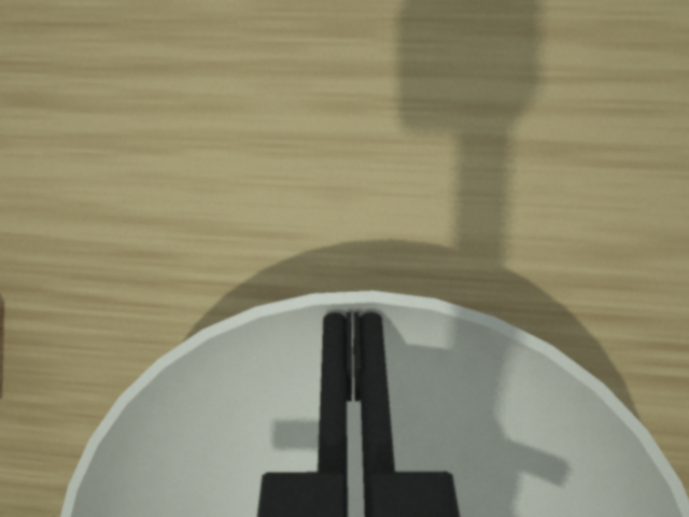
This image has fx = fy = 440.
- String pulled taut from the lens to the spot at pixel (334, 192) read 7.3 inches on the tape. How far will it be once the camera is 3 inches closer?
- 4.3 inches
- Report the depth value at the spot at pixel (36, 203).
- 7.7 inches
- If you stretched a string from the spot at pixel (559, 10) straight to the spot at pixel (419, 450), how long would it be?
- 7.4 inches
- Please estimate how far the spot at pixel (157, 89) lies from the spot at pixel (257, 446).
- 6.3 inches
